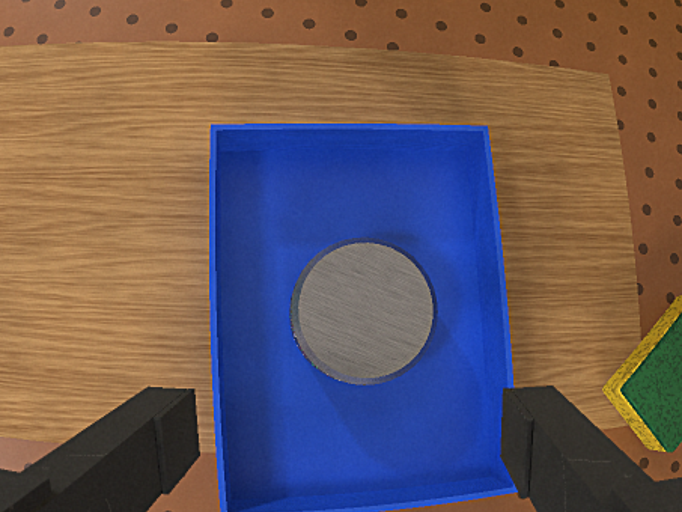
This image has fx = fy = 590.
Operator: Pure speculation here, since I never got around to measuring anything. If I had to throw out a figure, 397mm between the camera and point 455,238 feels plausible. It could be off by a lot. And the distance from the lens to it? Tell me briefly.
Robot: Depth: 382mm.
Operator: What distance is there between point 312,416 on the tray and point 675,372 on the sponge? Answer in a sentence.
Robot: They're about 247mm apart.
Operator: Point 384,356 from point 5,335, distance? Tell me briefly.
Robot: Just about 241mm.
